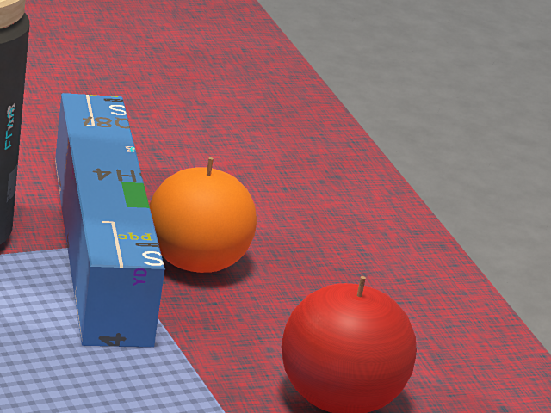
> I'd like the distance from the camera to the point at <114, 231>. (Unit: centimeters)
81.9 cm
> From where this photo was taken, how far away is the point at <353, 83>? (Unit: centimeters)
342.2 cm
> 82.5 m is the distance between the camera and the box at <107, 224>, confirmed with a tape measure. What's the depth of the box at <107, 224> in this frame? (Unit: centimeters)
82.5 m can't be right. It looks like about 82.5 cm.
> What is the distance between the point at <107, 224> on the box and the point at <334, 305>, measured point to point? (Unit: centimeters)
13.3 cm
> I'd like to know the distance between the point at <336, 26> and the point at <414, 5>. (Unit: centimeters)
29.3 cm
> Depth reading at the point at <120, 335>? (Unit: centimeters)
80.8 cm
